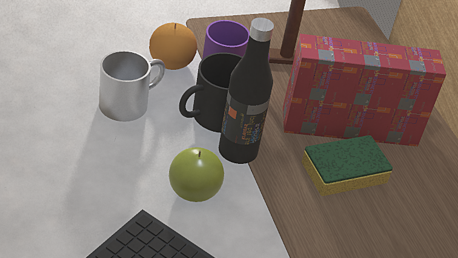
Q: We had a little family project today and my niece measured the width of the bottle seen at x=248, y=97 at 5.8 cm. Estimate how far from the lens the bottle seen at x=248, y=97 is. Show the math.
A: Real size ≈ 5.8 cm, as given
Edge pixels: (229, 86), (270, 94)
Size in the image = √((270 - 229)² + (94 - 86)²) = 42 px
Focal length ≈ 820 px
Distance from the camera = focal length · real size / size in the image = 820 · 5.8 / 42 = 113.2 cm
